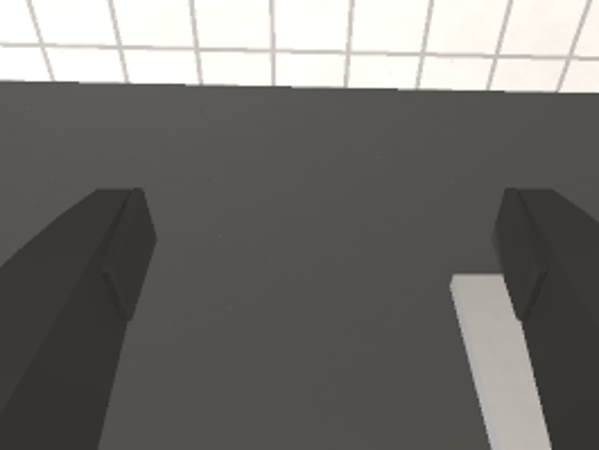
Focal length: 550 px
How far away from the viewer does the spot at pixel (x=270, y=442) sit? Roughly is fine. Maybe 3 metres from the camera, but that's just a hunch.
2.6 metres
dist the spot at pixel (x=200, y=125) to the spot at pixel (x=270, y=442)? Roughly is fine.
1.8 metres
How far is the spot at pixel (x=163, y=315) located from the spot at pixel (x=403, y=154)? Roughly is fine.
1 metre
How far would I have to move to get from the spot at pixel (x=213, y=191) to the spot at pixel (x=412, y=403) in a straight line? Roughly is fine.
1.4 metres
